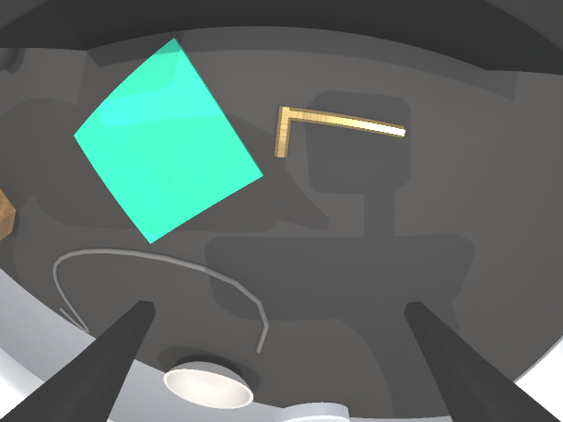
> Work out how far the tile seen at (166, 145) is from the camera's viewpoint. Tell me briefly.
Approximately 11.7 centimeters.
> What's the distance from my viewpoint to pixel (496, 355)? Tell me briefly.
The depth is 22.3 centimeters.
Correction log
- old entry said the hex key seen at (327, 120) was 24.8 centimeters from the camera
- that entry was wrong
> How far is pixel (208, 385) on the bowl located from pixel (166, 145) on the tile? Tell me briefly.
Somewhere around 22.4 centimeters.
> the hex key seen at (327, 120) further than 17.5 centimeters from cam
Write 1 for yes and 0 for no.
0
